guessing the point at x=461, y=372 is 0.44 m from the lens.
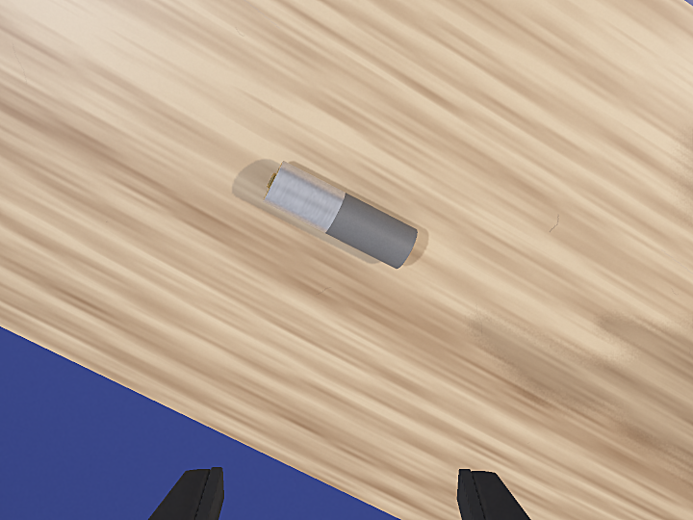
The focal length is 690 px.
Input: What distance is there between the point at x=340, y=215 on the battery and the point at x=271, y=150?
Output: 0.046 m
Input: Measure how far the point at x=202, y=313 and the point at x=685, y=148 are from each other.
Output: 0.245 m
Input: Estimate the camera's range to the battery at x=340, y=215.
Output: 0.308 m
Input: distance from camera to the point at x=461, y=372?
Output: 0.356 m
